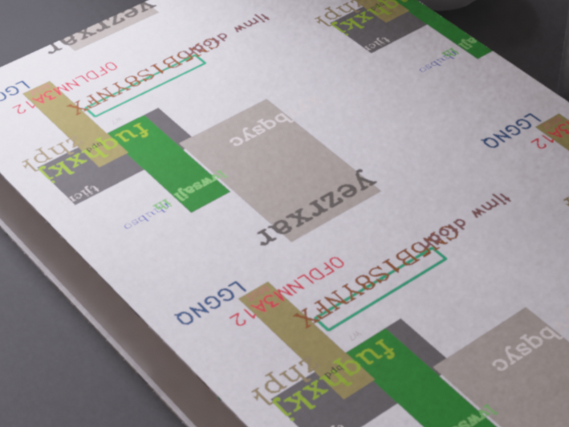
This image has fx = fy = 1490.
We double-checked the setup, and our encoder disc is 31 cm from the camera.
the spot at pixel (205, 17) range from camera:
47.9 cm
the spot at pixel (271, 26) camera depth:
47.5 cm
